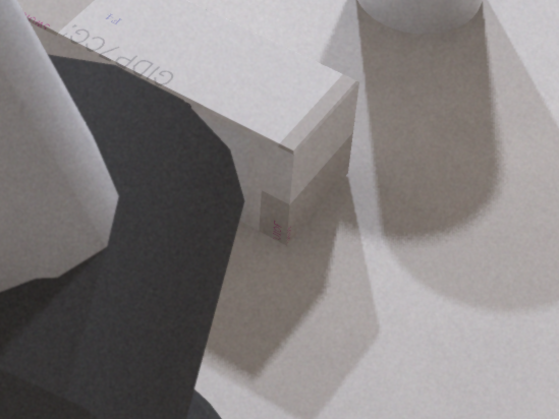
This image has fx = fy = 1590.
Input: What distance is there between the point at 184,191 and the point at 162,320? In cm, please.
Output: About 3.3 centimetres
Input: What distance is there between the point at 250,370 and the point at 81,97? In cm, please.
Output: About 16.1 centimetres
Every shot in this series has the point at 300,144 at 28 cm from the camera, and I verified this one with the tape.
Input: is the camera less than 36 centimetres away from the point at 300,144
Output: Yes
